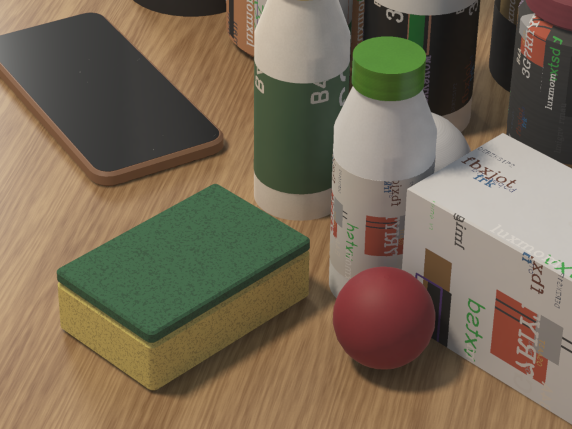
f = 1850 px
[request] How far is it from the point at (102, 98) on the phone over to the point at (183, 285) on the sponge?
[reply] Roughly 191 mm.
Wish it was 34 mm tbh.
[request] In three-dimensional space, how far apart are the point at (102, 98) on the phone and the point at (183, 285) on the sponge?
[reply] Roughly 191 mm.
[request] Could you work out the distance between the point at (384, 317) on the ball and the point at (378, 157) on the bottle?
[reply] Roughly 66 mm.
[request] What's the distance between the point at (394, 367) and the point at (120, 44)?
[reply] Roughly 291 mm.
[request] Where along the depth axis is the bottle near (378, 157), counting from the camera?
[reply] Roughly 760 mm.
